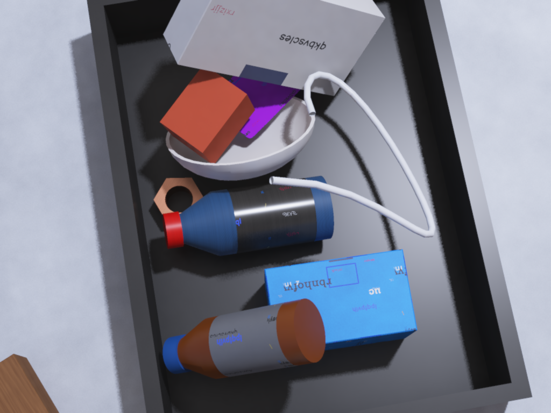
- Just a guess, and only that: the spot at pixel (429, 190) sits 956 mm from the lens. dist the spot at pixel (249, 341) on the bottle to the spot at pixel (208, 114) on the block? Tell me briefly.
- About 192 mm.
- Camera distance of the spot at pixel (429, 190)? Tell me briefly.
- Roughly 873 mm.
